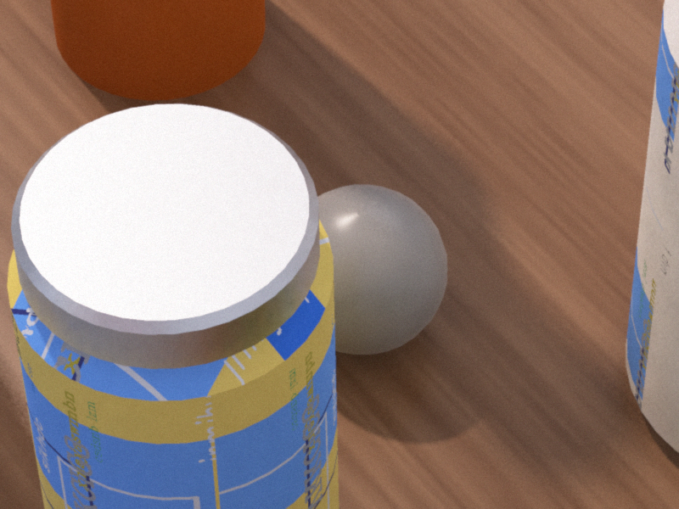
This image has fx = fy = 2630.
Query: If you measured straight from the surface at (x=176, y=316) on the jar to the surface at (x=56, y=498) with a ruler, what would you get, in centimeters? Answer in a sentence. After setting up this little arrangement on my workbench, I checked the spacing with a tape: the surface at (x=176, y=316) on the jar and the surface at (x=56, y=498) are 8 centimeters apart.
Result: As the crow flies, the surface at (x=176, y=316) on the jar to the surface at (x=56, y=498) is 8 centimeters.
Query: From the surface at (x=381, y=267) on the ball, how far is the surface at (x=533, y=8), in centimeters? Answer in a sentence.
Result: The Euclidean distance from the surface at (x=381, y=267) on the ball to the surface at (x=533, y=8) measures 14 centimeters.
